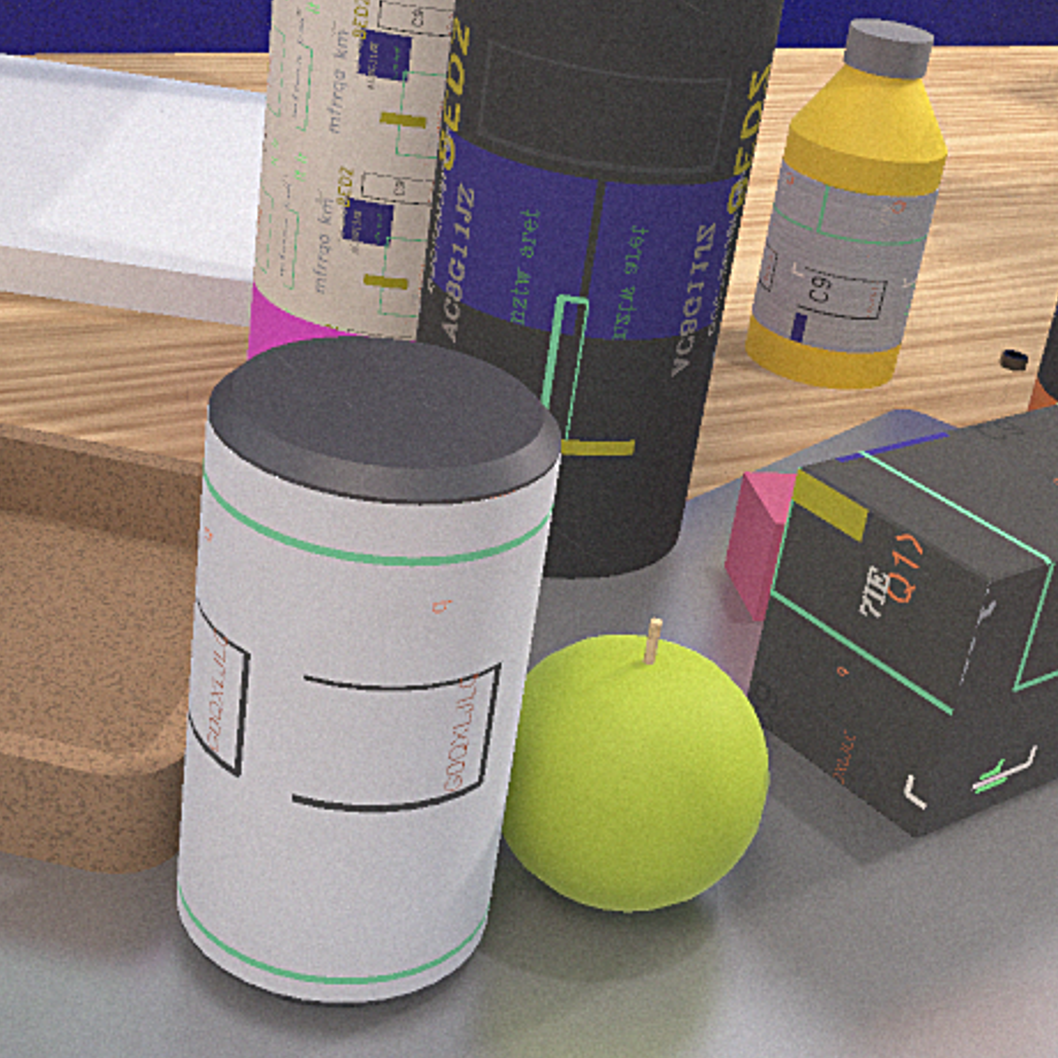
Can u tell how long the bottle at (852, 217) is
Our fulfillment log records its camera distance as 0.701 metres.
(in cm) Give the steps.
Distance = 70.1 cm (from the question)
Opposite edges: (815, 386), (893, 24)
Size in pixels = √((893 - 815)² + (386 - 24)²) = 370 px
Focal length ≈ 1940 px
Actual size = distance · size in pixels / focal length = 70.1 · 370 / 1940 = 13.4 cm
